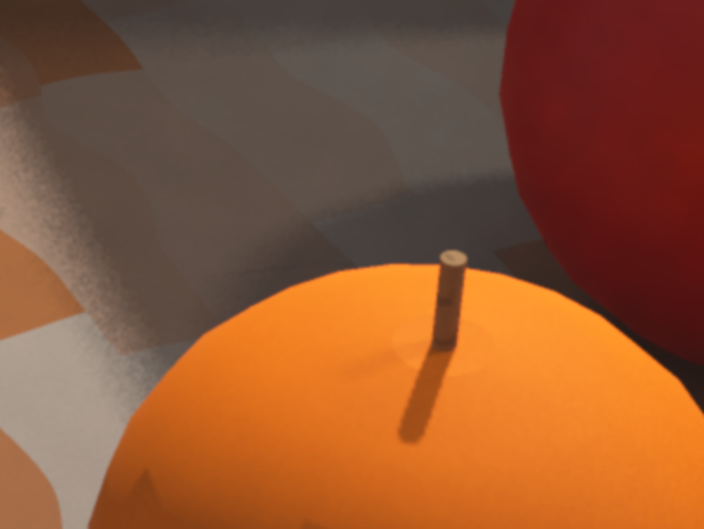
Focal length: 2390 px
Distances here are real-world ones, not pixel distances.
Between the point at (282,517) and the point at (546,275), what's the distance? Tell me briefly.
approx 5.6 in

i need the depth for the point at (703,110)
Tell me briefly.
11.7 in or so.

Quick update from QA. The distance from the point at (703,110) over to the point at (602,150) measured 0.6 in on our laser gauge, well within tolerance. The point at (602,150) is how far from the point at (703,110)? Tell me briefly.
Straight line: 0.6 in.

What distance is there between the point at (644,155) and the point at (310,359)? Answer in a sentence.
I get 3.3 in.

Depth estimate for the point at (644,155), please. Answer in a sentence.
The camera is 11.8 in from the point at (644,155).

